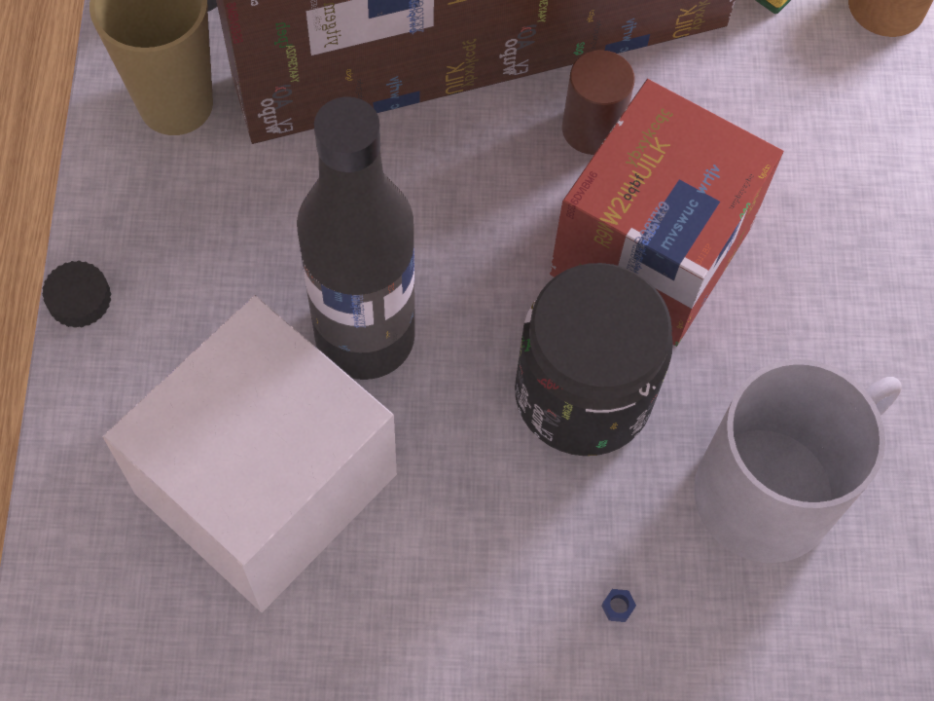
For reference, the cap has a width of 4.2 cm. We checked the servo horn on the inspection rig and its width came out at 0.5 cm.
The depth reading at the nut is 92.9 cm.
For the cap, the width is 4.2 cm.
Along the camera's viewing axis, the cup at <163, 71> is 97.6 cm out.
